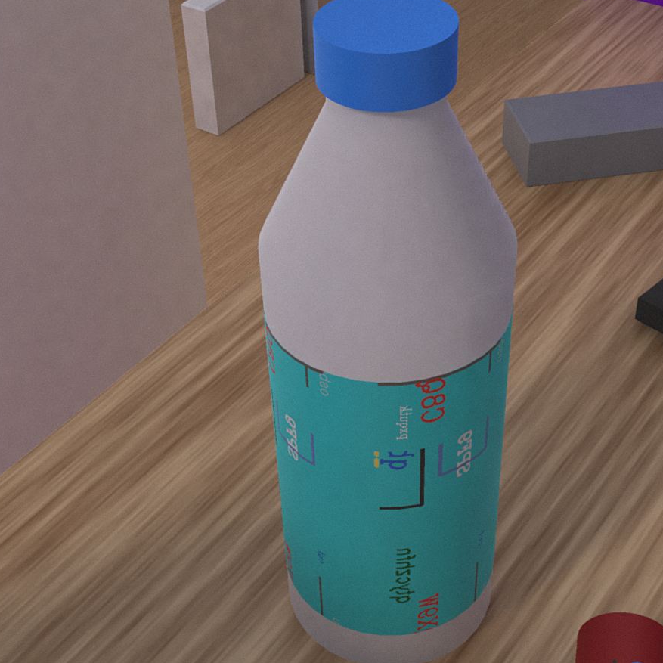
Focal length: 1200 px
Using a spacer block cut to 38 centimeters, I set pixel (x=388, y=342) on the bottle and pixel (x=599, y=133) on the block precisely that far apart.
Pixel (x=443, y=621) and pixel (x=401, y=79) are 21.4 centimeters apart.
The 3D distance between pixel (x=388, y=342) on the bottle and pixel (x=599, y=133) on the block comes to 38 centimeters.
